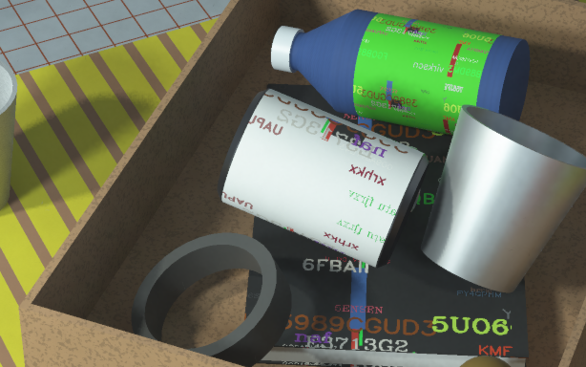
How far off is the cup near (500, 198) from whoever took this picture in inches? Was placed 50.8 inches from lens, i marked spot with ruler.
50.8
